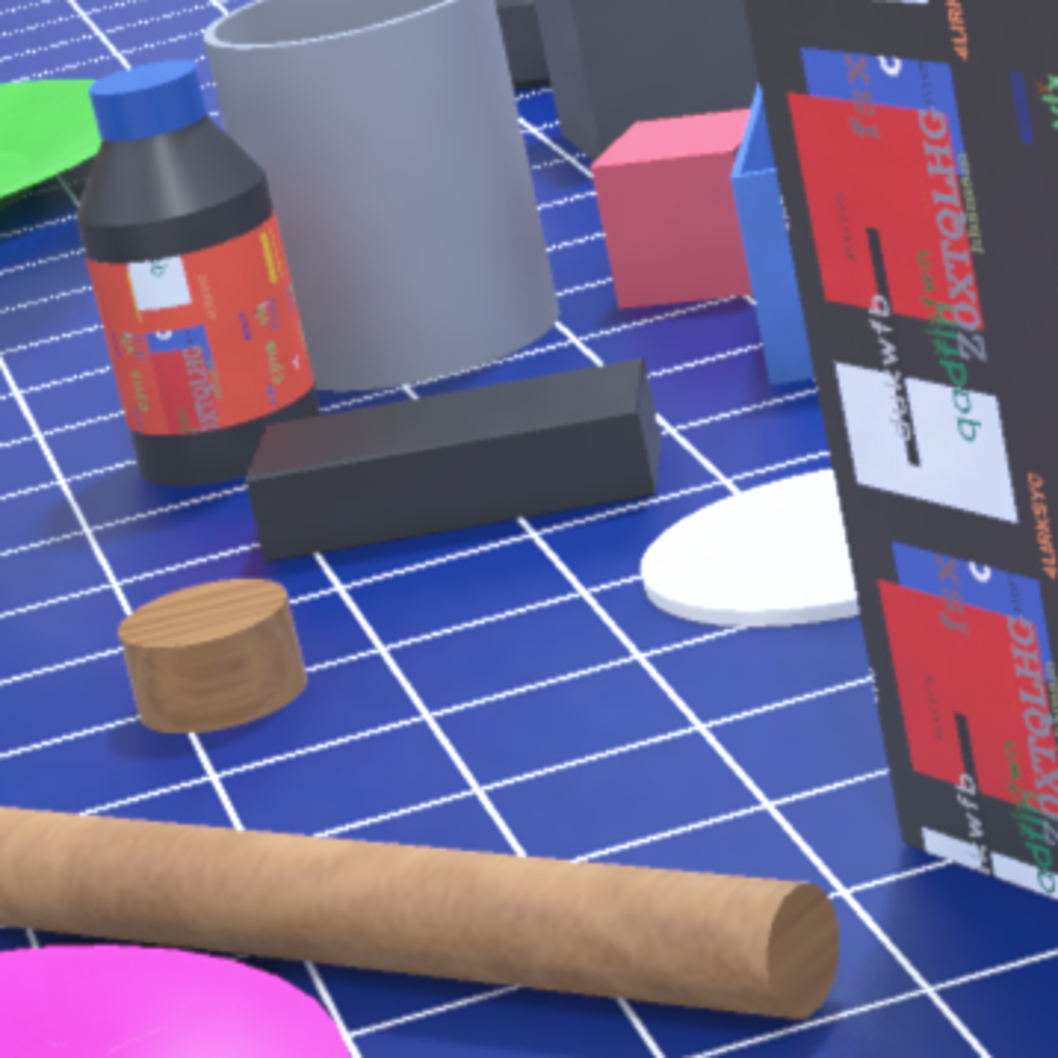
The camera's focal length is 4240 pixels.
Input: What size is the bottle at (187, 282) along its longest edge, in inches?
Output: around 4.4 inches
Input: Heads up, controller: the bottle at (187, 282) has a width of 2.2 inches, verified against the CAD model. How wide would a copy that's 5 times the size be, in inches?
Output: 11 inches
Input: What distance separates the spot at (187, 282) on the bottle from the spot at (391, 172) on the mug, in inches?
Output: around 3.3 inches
